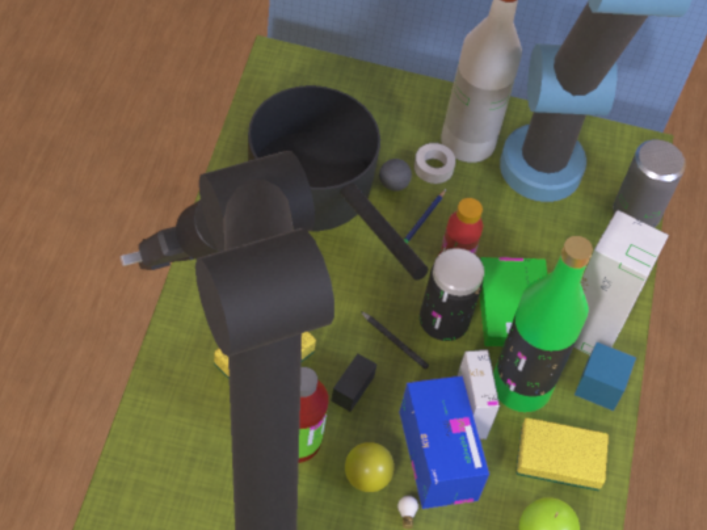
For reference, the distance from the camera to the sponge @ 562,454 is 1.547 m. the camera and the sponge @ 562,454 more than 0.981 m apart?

yes

